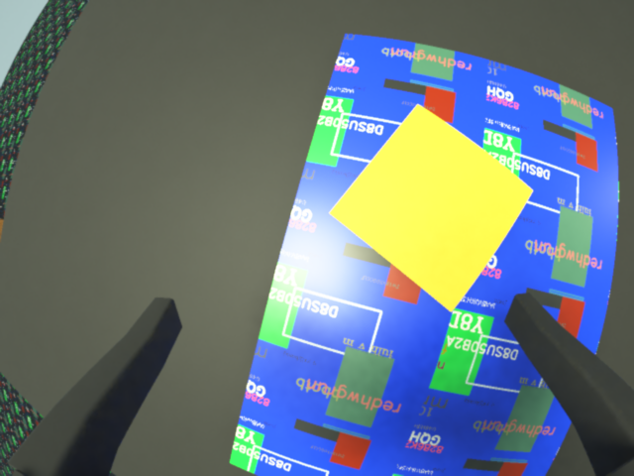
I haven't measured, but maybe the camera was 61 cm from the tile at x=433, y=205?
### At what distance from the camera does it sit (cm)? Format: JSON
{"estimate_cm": 12.9}

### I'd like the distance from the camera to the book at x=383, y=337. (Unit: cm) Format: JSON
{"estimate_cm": 12.8}

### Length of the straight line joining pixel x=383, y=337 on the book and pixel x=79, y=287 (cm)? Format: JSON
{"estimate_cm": 21}

